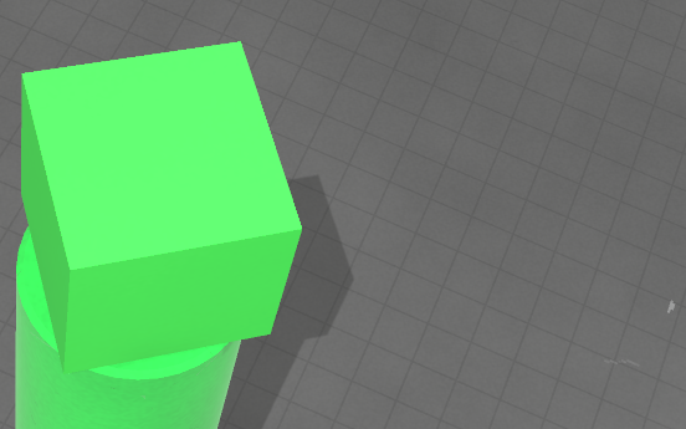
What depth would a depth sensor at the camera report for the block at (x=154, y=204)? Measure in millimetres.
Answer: approximately 170 mm
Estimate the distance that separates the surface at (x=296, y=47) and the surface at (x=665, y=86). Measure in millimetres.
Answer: approximately 93 mm
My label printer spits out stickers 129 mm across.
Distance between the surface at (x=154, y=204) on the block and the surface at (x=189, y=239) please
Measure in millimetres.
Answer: approximately 6 mm
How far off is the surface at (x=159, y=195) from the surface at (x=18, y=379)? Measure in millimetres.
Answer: approximately 53 mm
